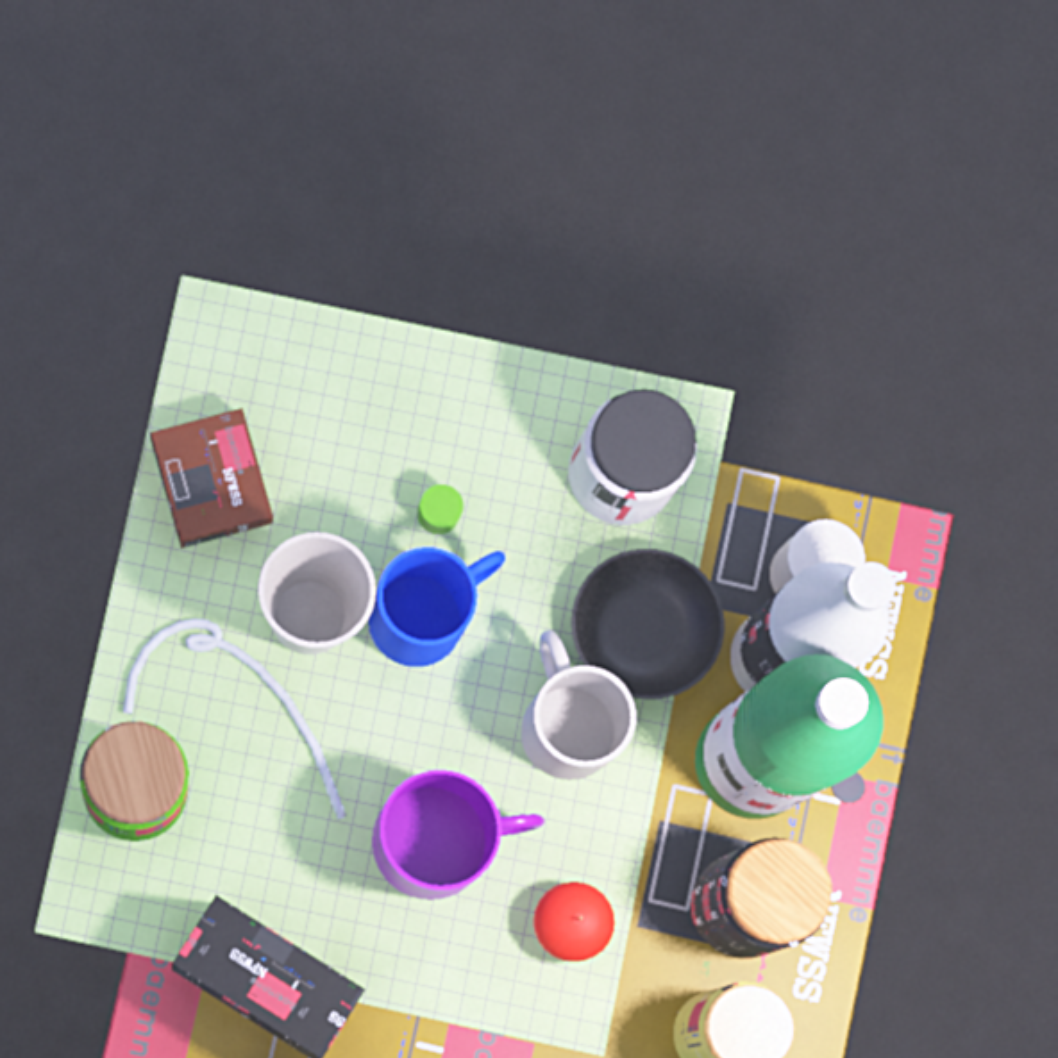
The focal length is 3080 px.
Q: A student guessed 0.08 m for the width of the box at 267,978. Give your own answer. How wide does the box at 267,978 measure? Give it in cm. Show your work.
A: Distance from the camera ~ 221.5 cm
Edges: (243, 1016), (290, 942)
Size in pixels = sqrt((290 - 243)**2 + (1016 - 942)**2) = 88 px
Real size = distance from the camera * size in pixels / focal length = 221.5 * 88 / 3080 = 6.3 cm
